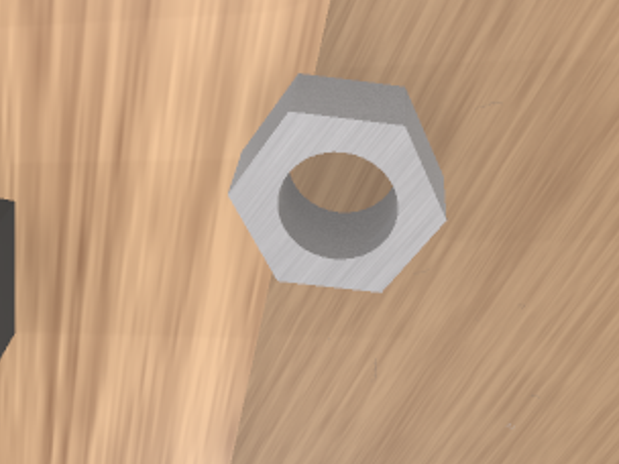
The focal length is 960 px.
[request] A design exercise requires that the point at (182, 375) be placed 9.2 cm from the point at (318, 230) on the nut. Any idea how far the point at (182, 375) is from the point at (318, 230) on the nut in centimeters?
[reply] 5.2
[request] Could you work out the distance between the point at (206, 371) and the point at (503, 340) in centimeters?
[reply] 6.3
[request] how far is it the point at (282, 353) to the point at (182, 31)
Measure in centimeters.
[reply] 7
